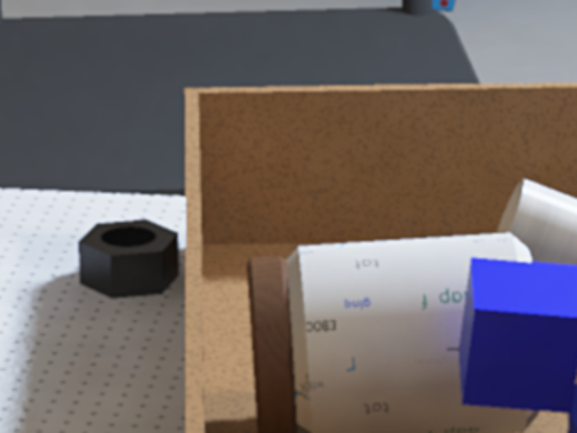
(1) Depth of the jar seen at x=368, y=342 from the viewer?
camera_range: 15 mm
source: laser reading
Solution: 15 mm can't be right. It looks like about 965 mm.
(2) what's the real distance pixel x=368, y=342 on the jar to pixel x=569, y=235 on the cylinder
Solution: About 161 mm
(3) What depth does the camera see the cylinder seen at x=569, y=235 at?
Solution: About 1095 mm
